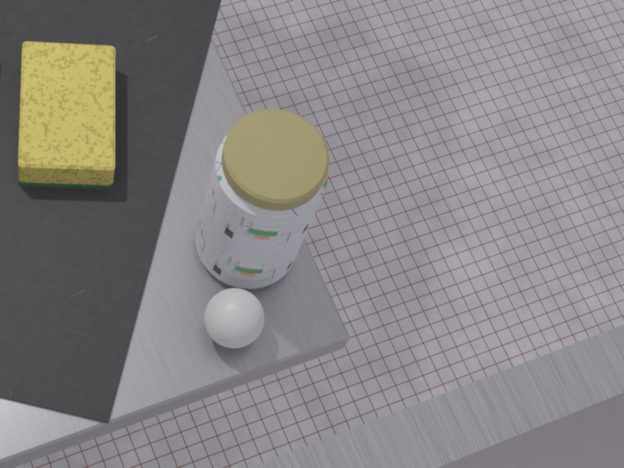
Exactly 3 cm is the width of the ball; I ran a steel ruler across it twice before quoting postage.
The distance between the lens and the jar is 64 cm.
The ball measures 3 cm across.
